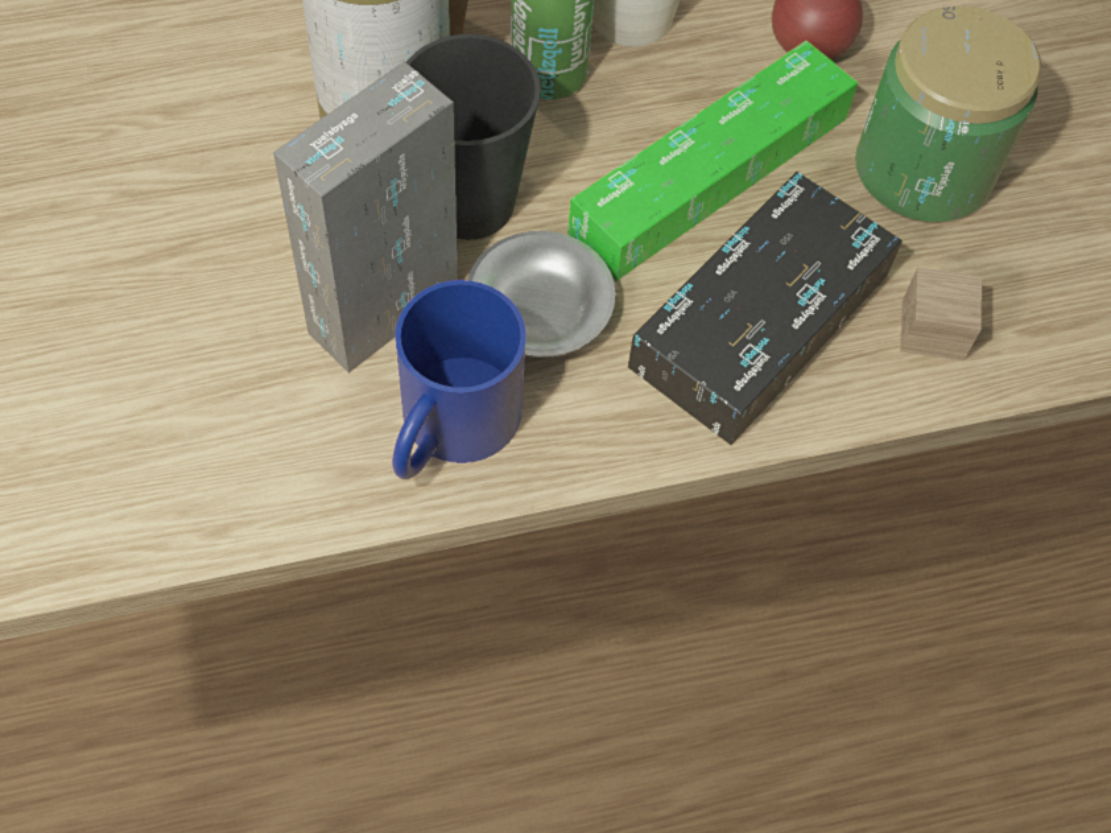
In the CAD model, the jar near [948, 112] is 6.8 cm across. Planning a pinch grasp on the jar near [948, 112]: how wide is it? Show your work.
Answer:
Physical size = 6.8 cm (from the question)
There's nothing to calculate: the width is 6.8 cm.
